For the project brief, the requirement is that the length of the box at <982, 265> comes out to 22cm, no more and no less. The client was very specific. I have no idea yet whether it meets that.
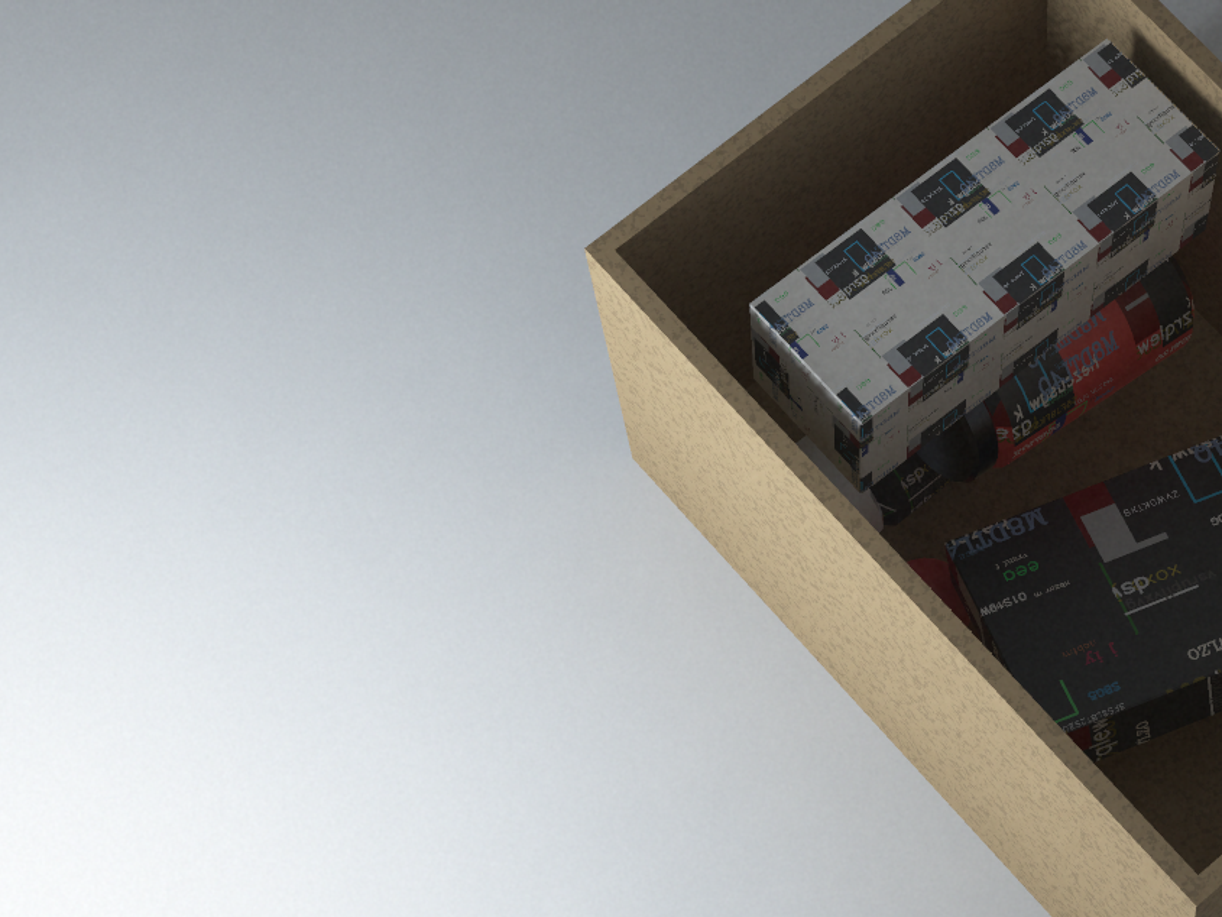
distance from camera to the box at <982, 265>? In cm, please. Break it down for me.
Real size ≈ 21.2 cm
Edges: (786, 413), (1180, 111)
Apparent size = √((1180 − 786)² + (413 − 111)²) = 496 px
Focal length ≈ 3800 px
Distance from the camera = focal length × real size / apparent size = 3800 × 21.2 / 496 = 162.4 cm
